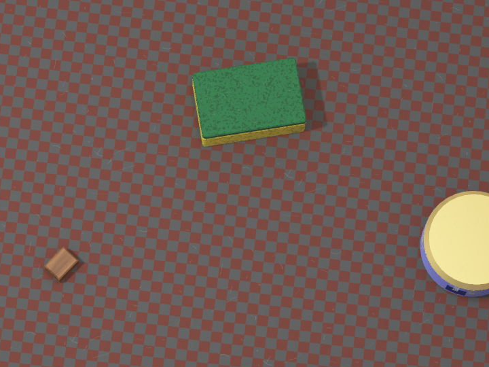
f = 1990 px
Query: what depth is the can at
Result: around 1.66m
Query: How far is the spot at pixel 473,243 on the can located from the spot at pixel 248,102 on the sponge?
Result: around 0.22m
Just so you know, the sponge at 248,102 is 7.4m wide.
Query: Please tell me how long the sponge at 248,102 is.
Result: around 0.09m
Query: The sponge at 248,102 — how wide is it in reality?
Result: About 0.06m, going by the photo. Is 7.4m a typo?
